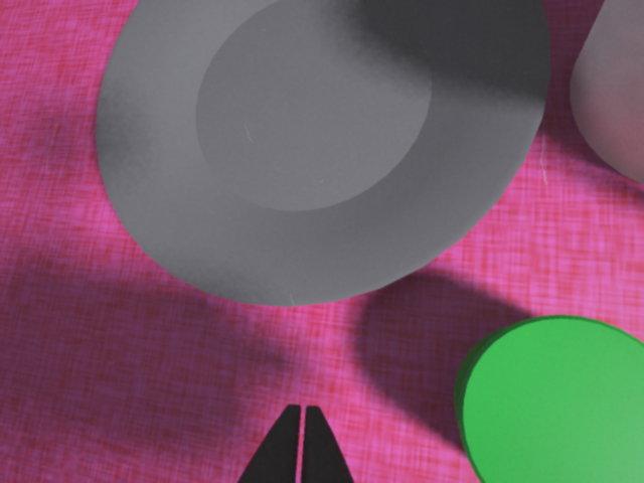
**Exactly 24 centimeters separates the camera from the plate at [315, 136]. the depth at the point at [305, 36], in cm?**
25.7 centimeters.

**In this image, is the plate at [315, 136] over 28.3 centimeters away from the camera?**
No.

